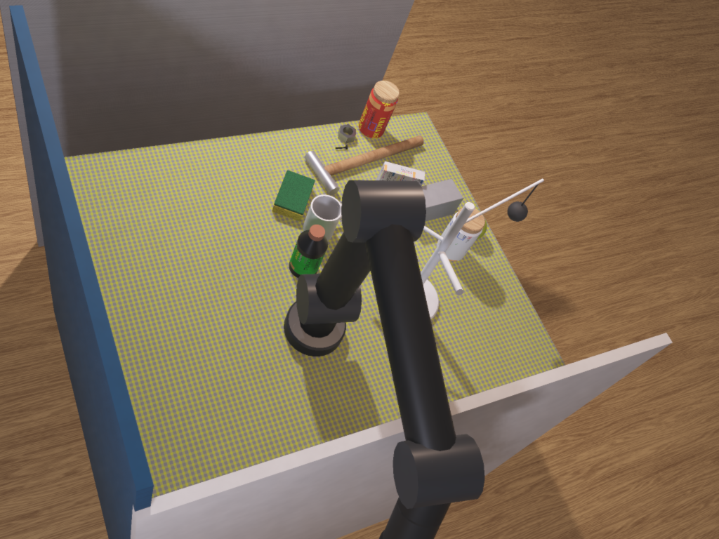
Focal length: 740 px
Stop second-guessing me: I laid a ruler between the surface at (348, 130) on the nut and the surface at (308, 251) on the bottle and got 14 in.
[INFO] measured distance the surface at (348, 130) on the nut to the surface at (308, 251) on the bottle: 14 in.
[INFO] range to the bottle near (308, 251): 46 in.
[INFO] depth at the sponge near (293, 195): 50 in.
